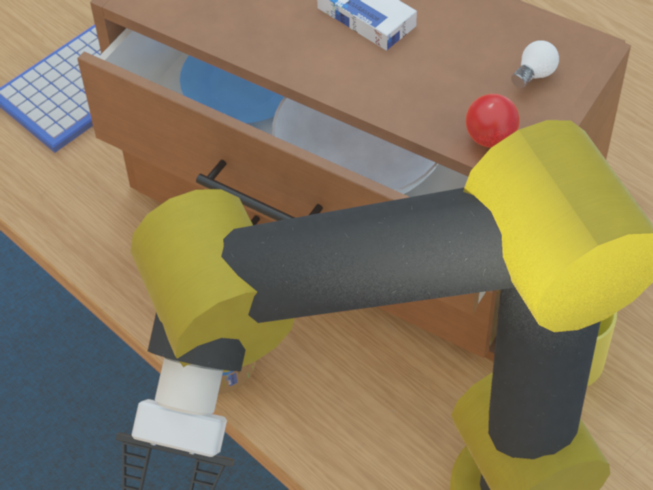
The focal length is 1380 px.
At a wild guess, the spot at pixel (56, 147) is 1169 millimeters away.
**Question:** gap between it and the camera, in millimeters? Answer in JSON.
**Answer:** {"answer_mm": 1709}

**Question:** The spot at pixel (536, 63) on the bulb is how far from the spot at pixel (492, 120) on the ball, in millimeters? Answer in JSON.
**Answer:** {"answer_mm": 101}

